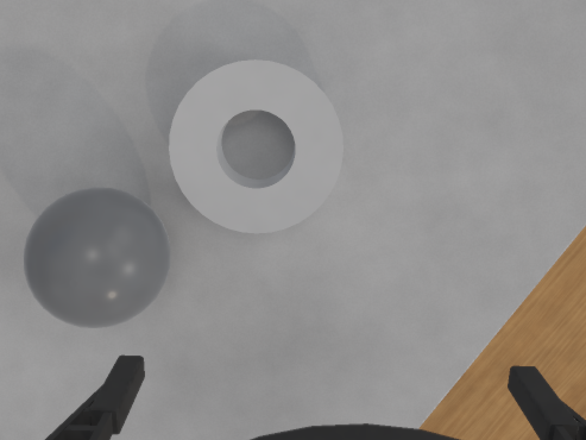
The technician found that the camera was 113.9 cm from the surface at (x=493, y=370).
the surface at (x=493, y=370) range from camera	113.9 cm
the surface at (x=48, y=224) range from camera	19.6 cm
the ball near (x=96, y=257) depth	19.1 cm
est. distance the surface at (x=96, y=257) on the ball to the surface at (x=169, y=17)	10.4 cm
